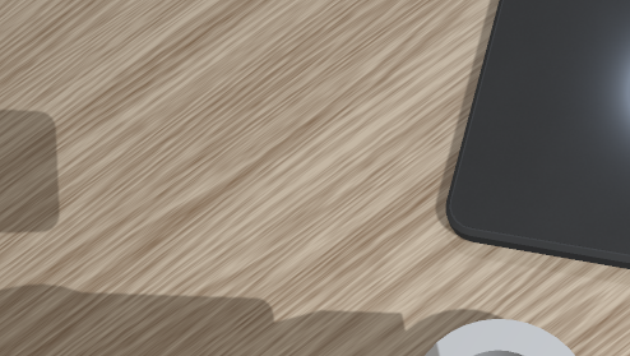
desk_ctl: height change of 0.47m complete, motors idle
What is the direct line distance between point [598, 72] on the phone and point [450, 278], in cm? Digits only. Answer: 8.1
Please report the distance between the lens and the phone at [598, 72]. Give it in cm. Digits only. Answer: 27
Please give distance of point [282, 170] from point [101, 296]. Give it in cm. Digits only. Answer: 7.5
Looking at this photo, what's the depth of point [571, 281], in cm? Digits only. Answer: 25.1
